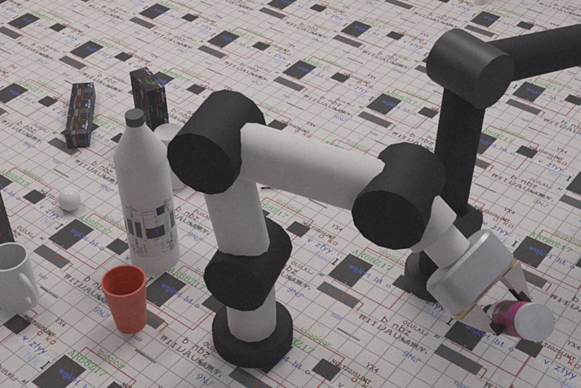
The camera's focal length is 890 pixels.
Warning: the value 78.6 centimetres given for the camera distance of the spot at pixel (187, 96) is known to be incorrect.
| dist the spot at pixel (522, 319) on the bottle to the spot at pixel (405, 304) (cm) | 39.1 |
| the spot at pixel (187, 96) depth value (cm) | 198.9 |
